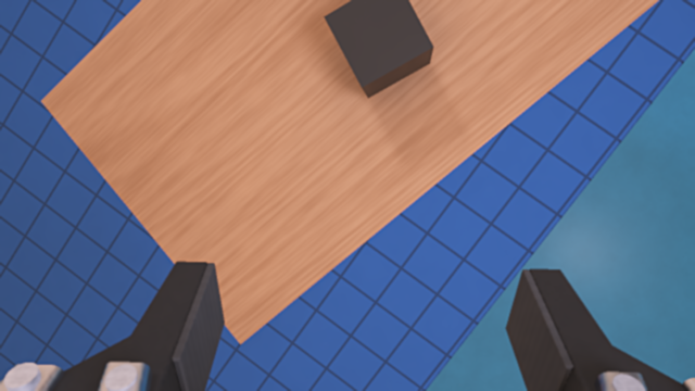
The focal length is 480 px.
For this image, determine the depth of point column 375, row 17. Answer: 33.1 cm.
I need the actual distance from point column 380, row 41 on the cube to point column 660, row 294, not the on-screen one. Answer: 128 cm.
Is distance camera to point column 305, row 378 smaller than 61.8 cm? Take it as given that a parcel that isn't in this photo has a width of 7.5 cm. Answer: Yep.
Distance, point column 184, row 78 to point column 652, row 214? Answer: 126.5 cm.
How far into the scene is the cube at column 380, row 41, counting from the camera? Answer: 33.2 cm.
